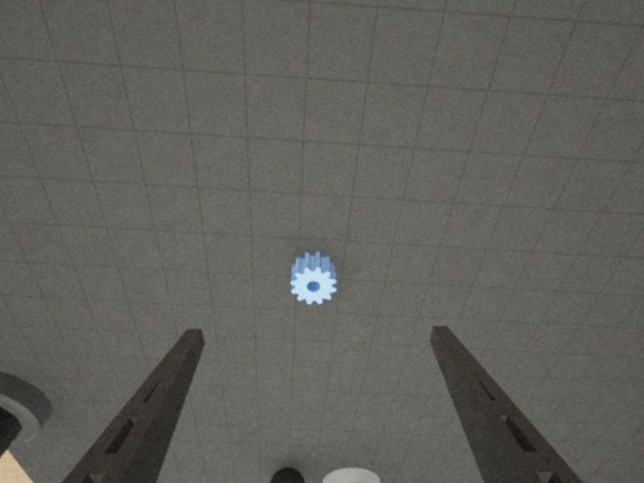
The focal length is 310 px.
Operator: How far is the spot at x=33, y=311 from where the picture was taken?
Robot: roughly 9.3 in
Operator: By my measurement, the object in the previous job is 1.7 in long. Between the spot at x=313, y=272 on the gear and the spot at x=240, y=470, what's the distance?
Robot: roughly 12.3 in
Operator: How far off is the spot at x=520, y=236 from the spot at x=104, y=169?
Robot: roughly 10.7 in
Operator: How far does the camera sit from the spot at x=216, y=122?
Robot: roughly 6.7 in
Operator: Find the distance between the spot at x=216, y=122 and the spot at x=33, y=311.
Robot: roughly 8.6 in
